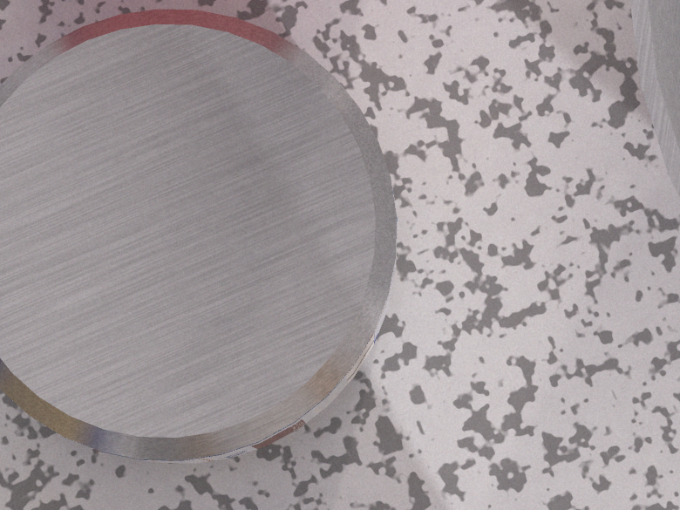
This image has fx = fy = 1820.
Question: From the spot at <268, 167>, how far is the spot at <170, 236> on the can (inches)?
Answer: Approx. 0.9 inches.

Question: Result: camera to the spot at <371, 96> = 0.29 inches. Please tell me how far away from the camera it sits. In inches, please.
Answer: I think there's been a mix-up: it looks like 14.7 inches, not 0.29 inches.

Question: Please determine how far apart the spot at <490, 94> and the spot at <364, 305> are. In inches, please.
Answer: Approx. 2.5 inches.

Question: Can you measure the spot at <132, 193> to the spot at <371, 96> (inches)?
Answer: Approx. 2.4 inches.

